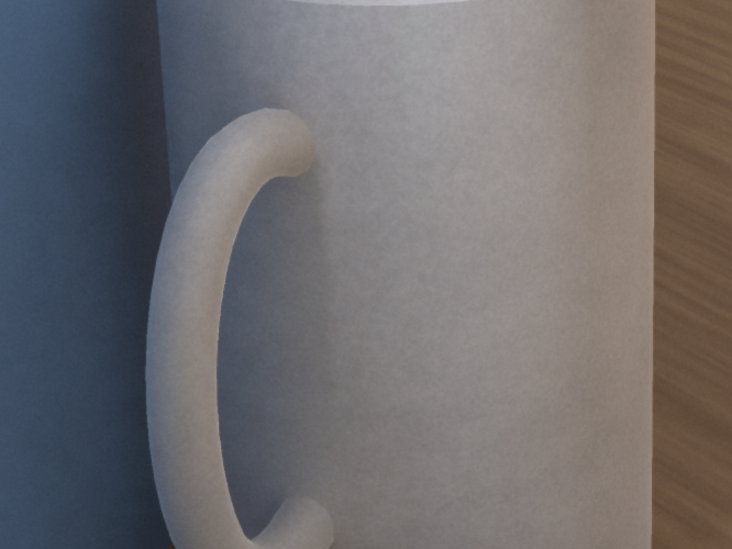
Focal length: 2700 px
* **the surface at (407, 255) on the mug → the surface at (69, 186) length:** 5.4 cm.
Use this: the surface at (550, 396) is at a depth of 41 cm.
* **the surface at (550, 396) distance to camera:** 41 cm.
